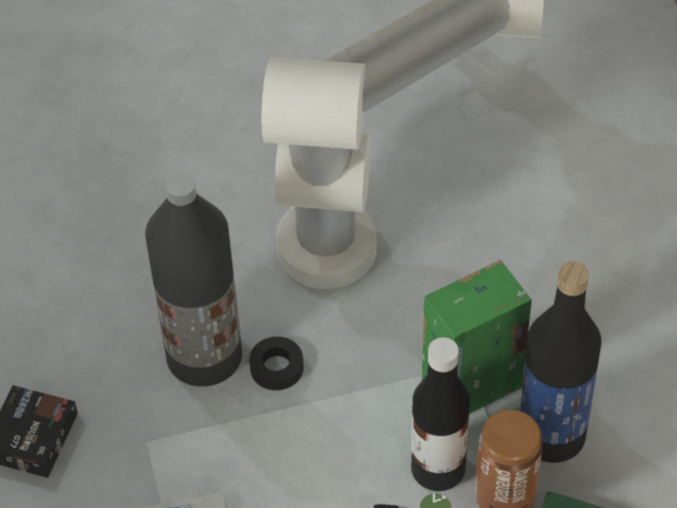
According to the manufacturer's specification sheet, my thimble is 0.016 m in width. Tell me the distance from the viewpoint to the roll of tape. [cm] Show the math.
Actual size ~ 6.0 cm
Edge pixels: (249, 363), (303, 363)
Size in pixels = 303 - 249 = 54 px
Focal length ~ 1840 px
Distance from the camera = focal length * actual size / size in pixels = 1840 * 6.0 / 54 = 204.4 cm
